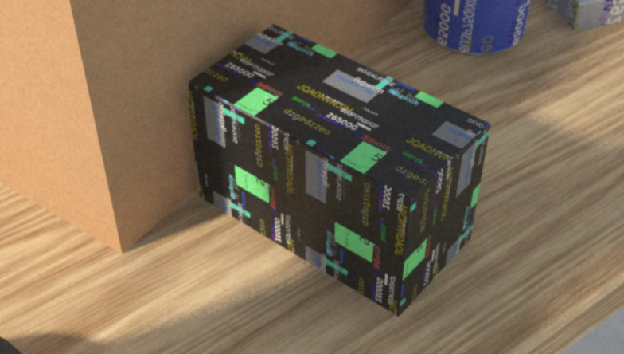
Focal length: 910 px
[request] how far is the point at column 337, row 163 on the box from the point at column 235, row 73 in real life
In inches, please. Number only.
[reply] 3.1
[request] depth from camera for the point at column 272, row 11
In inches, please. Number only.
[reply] 18.7
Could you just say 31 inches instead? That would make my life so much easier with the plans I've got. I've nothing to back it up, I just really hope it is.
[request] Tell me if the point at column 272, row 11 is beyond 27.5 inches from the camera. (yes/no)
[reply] no
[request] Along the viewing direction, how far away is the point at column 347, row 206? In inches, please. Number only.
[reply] 15.7
